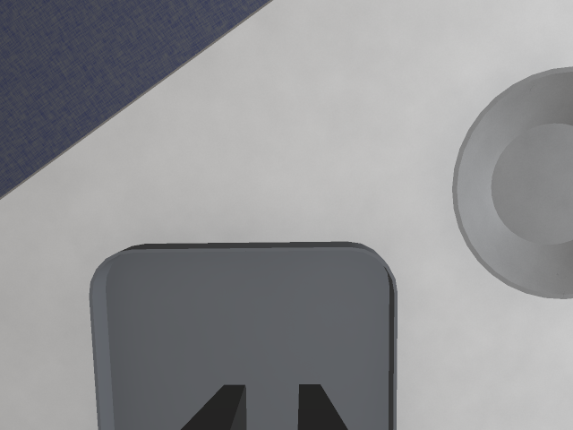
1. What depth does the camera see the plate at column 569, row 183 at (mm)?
282
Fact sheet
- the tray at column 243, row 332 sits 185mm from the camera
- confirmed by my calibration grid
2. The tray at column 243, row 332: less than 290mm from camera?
Yes
